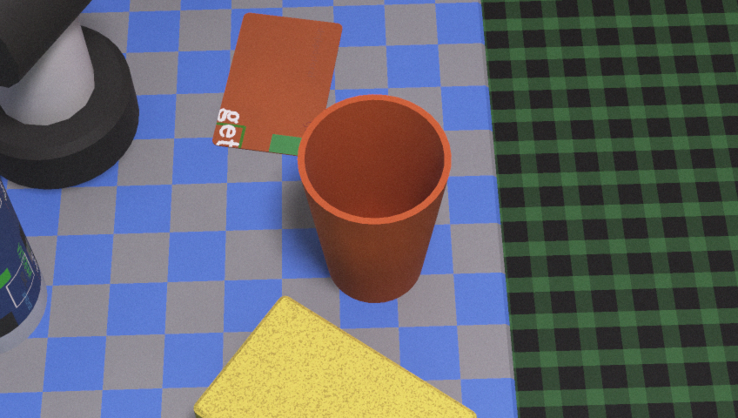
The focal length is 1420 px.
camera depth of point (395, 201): 0.68m.
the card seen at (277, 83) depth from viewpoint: 0.74m.
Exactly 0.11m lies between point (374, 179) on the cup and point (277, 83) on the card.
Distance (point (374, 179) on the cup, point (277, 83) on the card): 0.11m.
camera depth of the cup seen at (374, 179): 0.72m.
